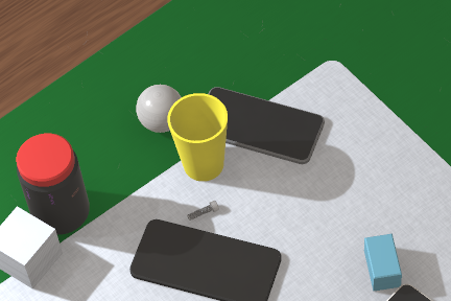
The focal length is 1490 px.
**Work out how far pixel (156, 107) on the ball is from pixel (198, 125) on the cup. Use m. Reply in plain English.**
Roughly 0.06m.

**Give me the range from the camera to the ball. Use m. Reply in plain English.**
1.74m.

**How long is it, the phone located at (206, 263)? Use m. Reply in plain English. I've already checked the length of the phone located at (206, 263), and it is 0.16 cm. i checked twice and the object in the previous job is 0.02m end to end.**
About 0.16m, going by the photo. Is 0.16 cm a typo?

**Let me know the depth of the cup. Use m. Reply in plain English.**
About 1.73m.

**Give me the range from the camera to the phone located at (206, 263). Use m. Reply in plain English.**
I'd estimate 1.67m.

